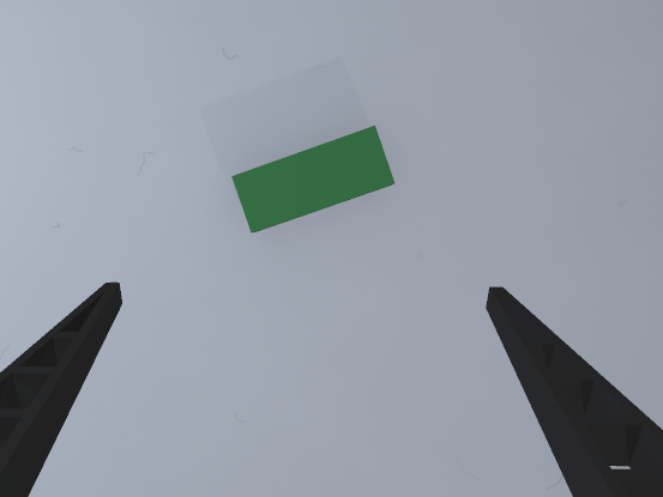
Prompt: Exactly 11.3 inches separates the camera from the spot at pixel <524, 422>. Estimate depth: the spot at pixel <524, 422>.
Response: 11.3 inches

